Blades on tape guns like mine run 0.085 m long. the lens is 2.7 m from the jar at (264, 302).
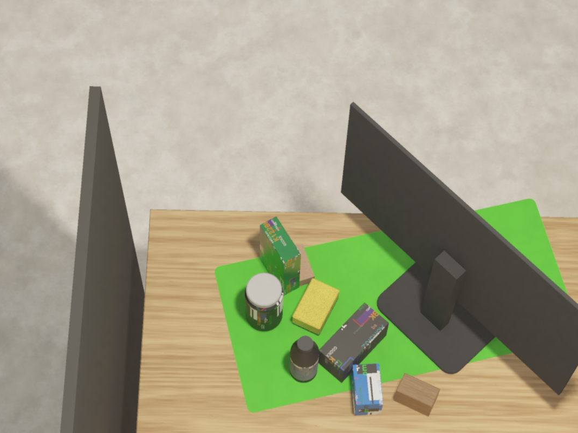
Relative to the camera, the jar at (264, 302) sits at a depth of 2.7 m.
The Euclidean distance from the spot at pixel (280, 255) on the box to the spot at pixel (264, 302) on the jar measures 0.09 m.
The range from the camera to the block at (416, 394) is 2.71 m.
